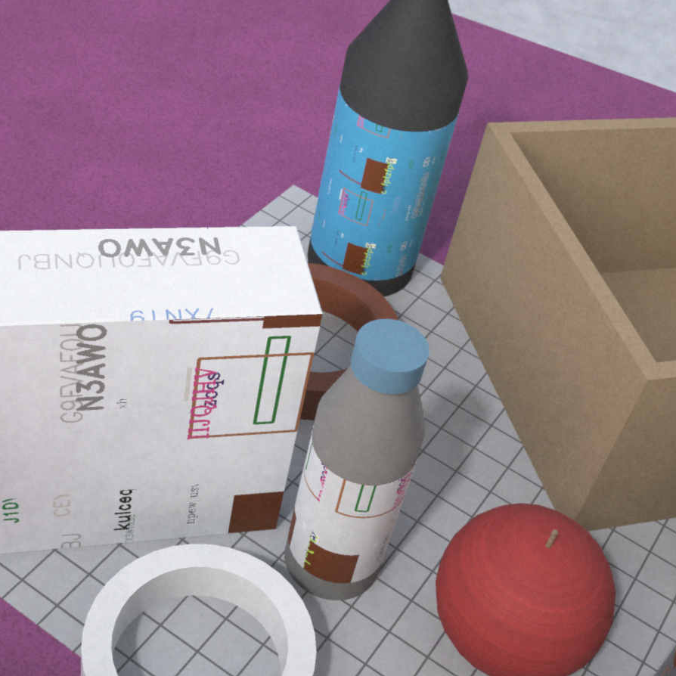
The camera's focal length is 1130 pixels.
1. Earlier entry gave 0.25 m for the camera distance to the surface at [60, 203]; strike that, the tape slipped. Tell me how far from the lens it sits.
0.717 m.
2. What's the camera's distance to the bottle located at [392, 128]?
0.612 m.
